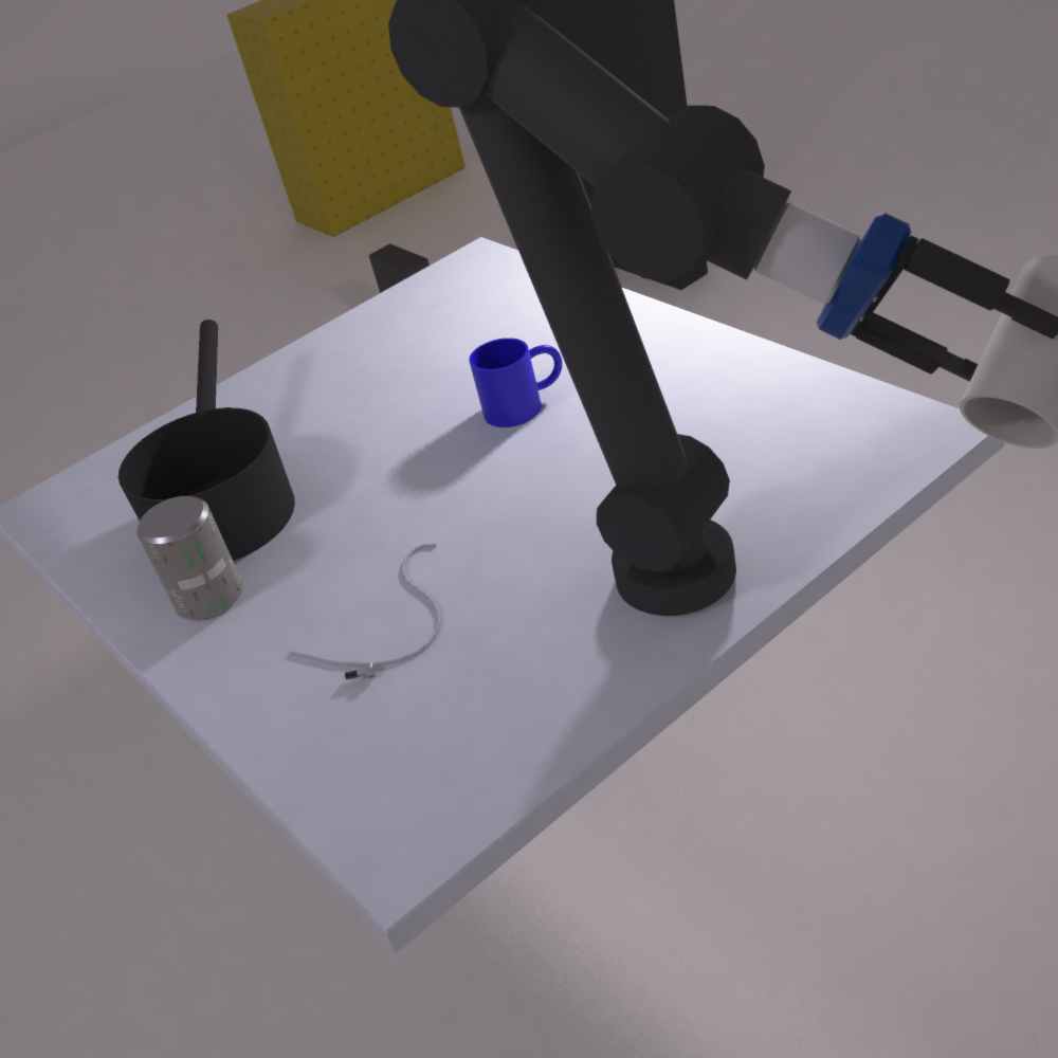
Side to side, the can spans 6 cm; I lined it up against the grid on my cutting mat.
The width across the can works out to 6 cm.
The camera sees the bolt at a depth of 99 cm.
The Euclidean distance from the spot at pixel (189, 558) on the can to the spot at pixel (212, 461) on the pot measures 21 cm.
